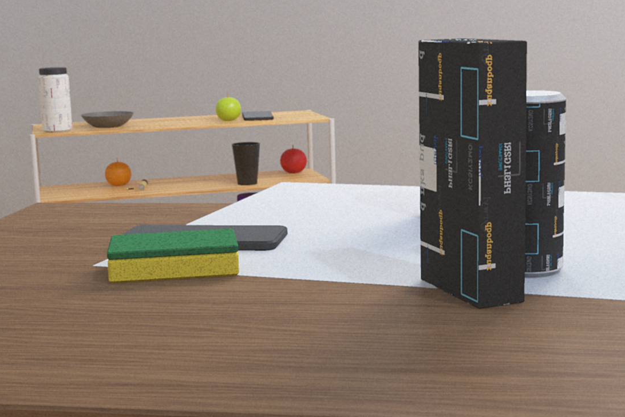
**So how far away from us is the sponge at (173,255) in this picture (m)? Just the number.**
0.794

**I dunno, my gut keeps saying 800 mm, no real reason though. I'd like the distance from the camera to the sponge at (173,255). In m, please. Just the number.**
0.794

